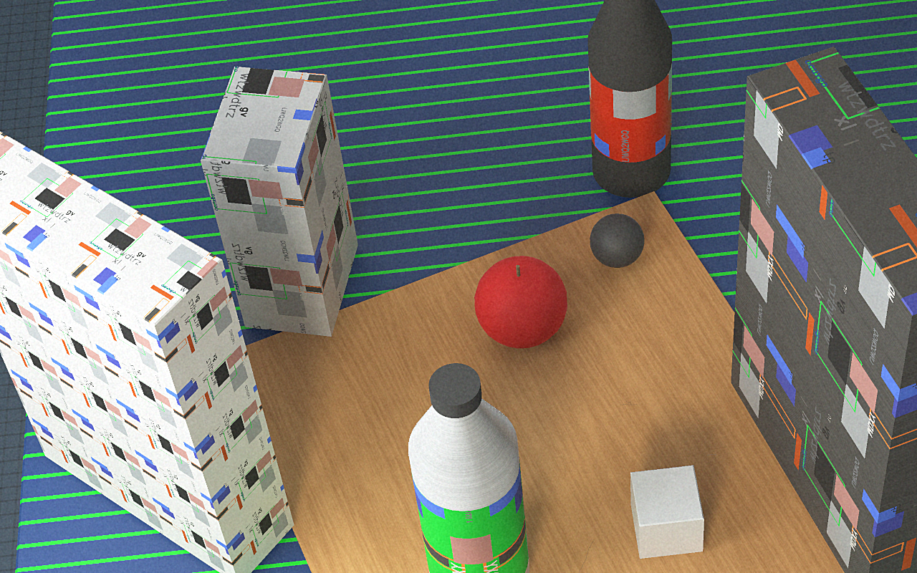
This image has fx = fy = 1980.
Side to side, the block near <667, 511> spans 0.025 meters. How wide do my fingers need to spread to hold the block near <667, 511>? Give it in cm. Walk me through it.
Real span ≈ 2.5 cm (given)
There's nothing to calculate: the width is 2.5 cm.
